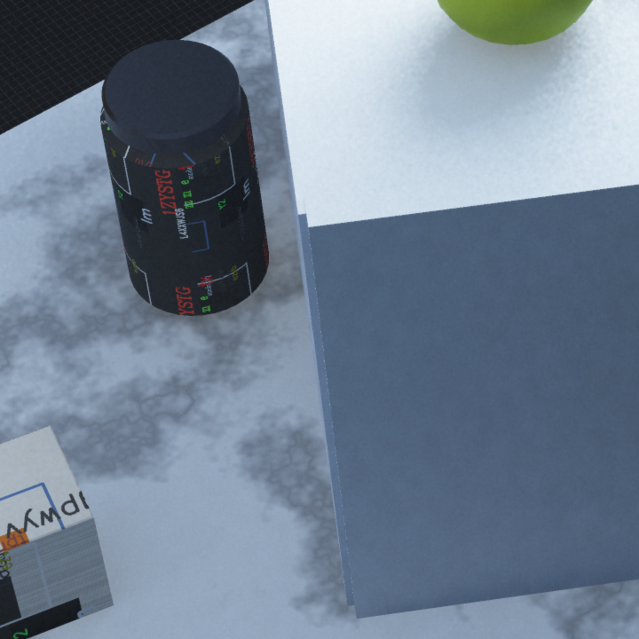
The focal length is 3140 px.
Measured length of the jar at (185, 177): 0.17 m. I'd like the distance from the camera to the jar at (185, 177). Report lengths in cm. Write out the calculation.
Actual span ≈ 17.0 cm (as stated)
Edges: (162, 41), (207, 313)
Span in the image = √((207 - 162)² + (313 - 41)²) = 276 px
Distance = focal length × actual span / span in the image = 3140 × 17.0 / 276 = 193.4 cm
